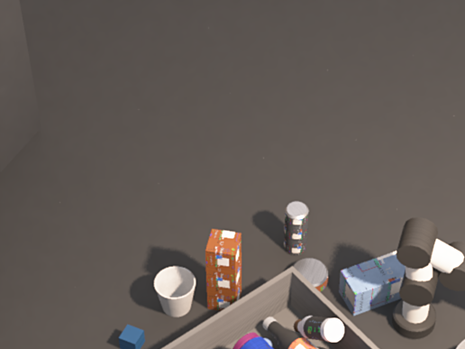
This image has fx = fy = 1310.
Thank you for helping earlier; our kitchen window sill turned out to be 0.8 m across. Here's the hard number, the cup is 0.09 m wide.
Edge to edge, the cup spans 0.09 m.
